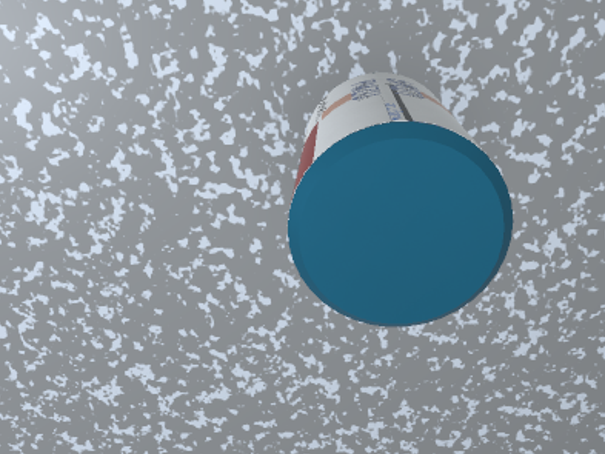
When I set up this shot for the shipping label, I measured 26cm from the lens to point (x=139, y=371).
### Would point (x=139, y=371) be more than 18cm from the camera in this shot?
Yes

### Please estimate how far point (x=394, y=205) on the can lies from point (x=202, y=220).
12cm

